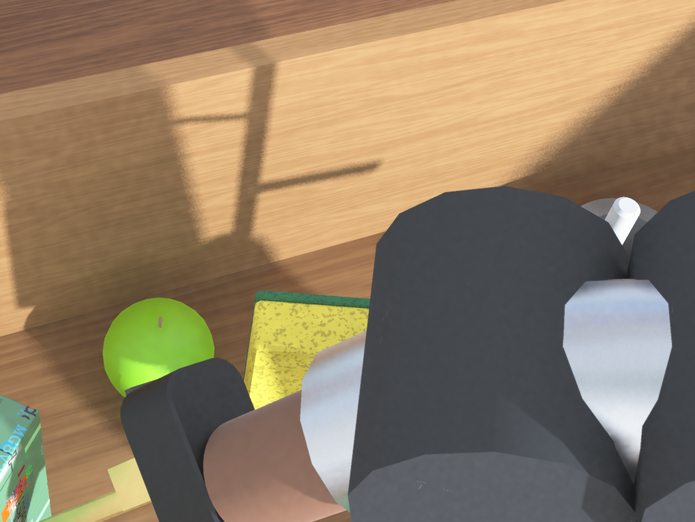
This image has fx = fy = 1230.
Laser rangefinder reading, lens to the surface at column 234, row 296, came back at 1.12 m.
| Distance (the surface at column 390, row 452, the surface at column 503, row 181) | 0.71 m |
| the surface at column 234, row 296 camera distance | 1.12 m |
